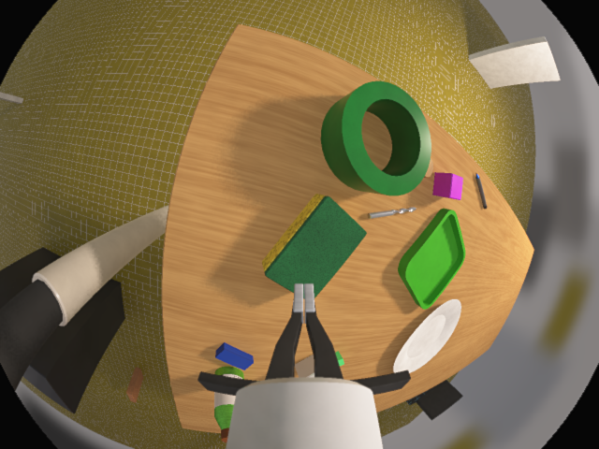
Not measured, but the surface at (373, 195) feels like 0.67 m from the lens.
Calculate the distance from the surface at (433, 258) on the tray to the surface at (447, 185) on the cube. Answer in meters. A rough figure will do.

Straight line: 0.12 m.

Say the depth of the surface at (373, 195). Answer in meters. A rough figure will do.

Roughly 0.23 m from the viewpoint.

